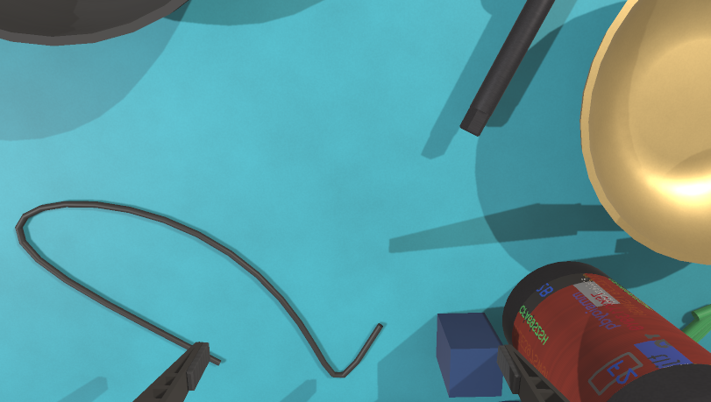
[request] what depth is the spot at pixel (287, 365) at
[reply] 24.2cm
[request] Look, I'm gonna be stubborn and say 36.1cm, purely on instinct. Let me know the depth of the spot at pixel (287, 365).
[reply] 24.2cm
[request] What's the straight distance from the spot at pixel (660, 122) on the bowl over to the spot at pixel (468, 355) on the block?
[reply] 13.7cm
